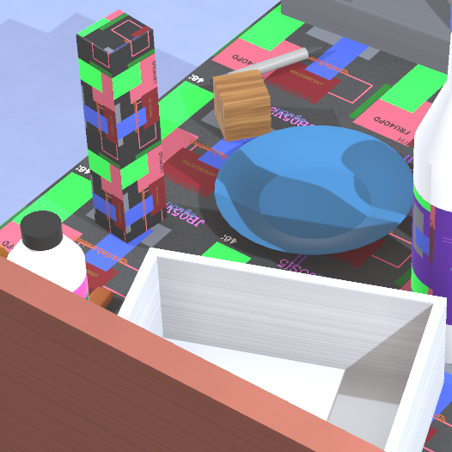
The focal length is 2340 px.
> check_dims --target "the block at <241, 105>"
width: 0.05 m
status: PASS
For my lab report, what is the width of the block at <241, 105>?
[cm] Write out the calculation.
True size ≈ 5.0 cm, as given
So the width is 5.0 cm.
